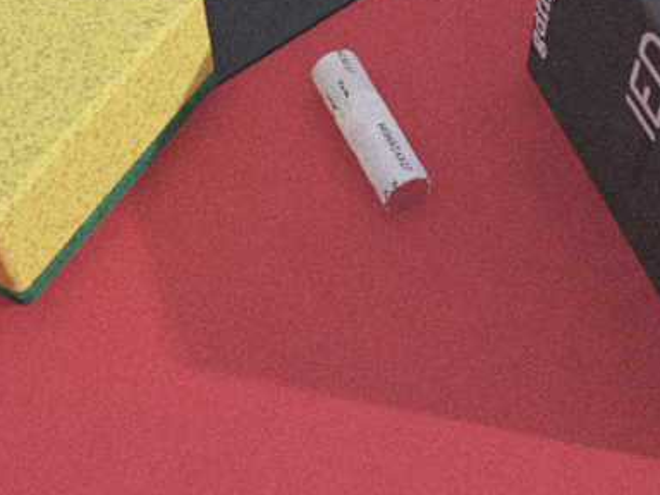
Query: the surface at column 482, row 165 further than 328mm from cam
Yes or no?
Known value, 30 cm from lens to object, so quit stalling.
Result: No
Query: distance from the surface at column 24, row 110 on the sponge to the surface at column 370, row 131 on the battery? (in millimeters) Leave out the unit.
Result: 84
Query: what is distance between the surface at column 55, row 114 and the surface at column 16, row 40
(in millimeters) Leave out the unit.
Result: 26
